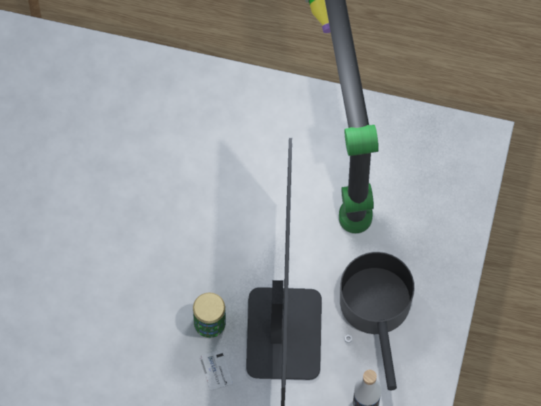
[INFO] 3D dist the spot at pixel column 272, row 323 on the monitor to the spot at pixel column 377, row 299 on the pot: 30 centimeters
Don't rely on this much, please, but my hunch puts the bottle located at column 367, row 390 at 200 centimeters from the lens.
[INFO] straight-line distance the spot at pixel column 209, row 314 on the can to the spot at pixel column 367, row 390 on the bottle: 41 centimeters
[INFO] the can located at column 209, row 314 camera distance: 531 centimeters
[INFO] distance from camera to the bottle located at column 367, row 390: 517 centimeters
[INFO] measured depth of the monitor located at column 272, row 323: 526 centimeters
